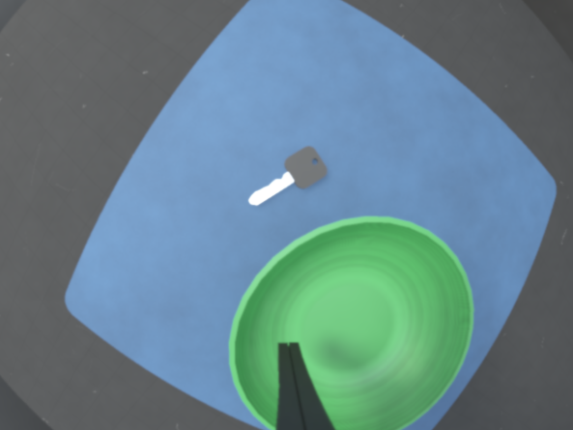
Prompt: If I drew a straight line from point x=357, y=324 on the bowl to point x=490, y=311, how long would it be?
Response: Approx. 12.6cm

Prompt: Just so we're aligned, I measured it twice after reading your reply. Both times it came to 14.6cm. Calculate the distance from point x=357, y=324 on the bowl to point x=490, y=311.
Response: 14.6cm

